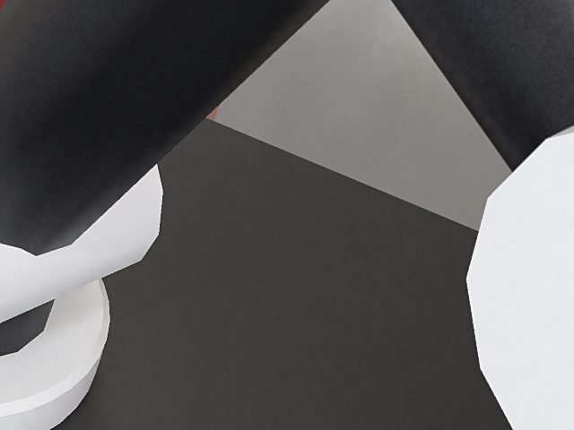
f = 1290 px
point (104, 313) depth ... 63cm.
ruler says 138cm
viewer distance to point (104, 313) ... 138cm.
